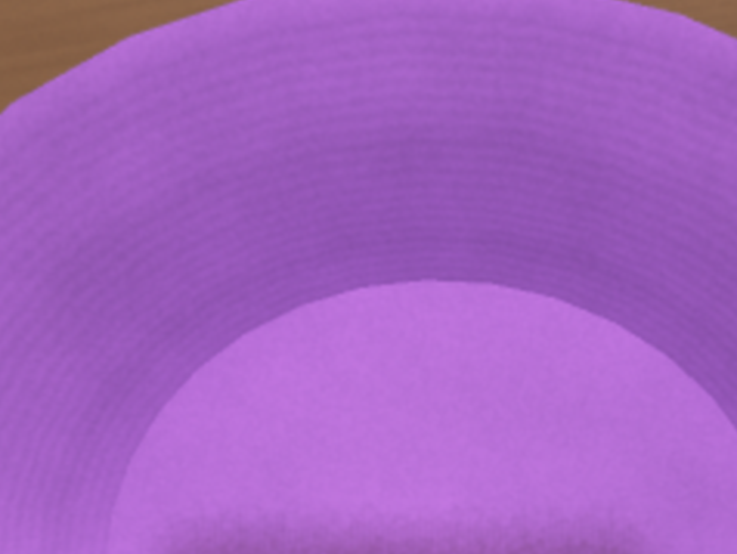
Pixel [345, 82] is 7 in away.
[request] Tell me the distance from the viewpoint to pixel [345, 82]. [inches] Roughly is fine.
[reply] 7 in
